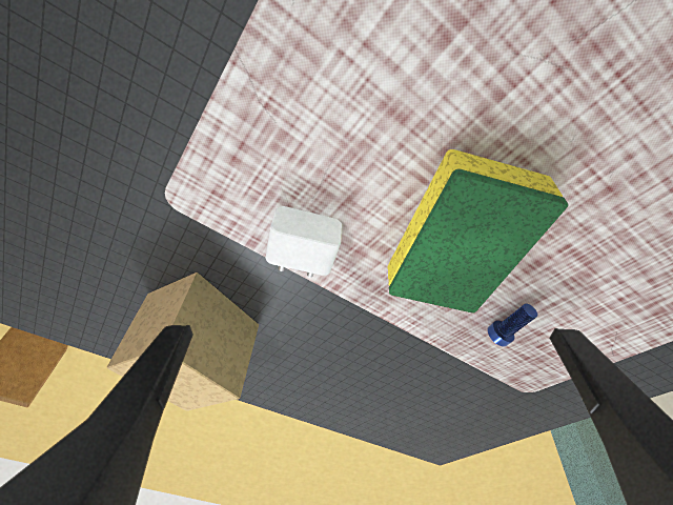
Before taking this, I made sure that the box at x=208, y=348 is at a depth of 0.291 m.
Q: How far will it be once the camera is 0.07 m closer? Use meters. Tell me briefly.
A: Going by the figure you gave, it's 0.221 m.
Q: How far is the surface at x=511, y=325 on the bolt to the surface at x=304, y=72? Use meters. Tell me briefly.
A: It comes to 0.253 m.
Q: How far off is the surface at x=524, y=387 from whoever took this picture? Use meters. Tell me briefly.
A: The camera is 0.406 m from the surface at x=524, y=387.
